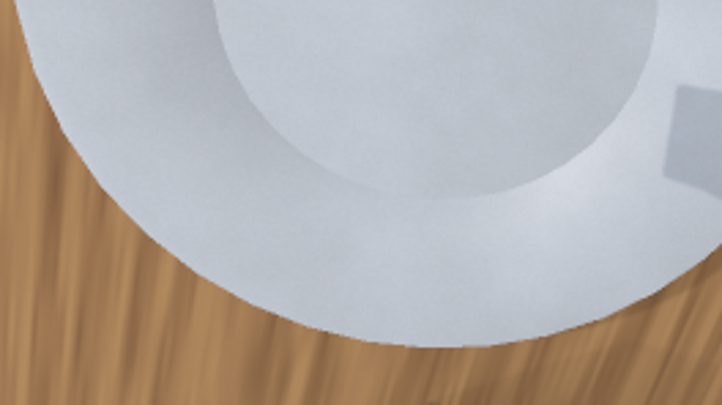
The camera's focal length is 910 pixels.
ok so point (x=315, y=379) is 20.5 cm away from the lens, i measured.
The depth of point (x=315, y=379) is 20.5 cm.
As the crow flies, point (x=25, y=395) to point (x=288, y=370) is 5.7 cm.
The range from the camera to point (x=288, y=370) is 20.5 cm.
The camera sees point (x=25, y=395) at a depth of 21.7 cm.
